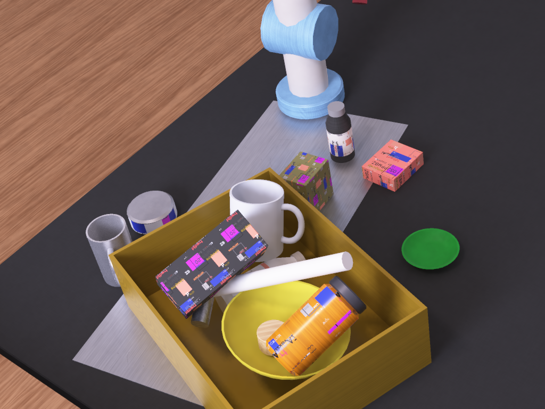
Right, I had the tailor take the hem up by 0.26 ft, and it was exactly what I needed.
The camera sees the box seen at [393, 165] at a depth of 5.4 ft.
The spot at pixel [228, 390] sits 4.5 ft from the camera.
